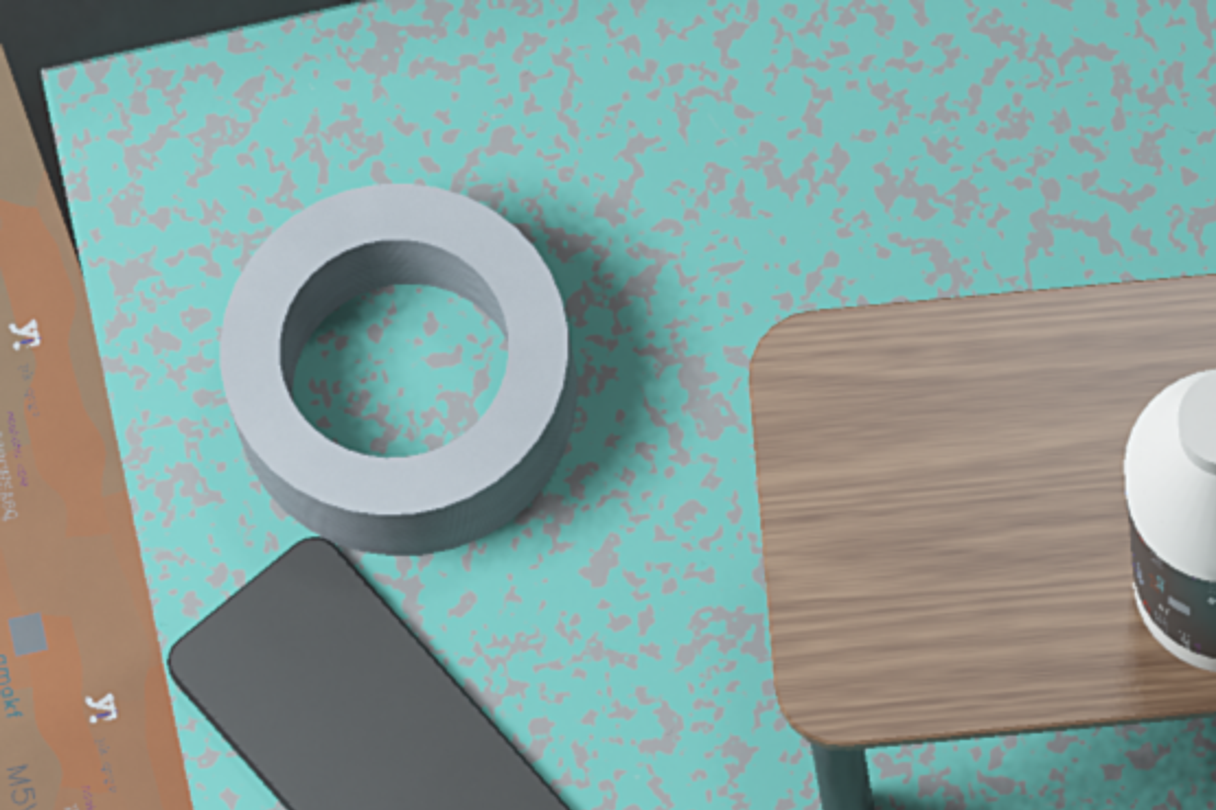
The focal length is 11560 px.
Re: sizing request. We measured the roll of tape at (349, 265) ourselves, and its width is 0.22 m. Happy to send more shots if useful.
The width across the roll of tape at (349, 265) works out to 0.22 m.
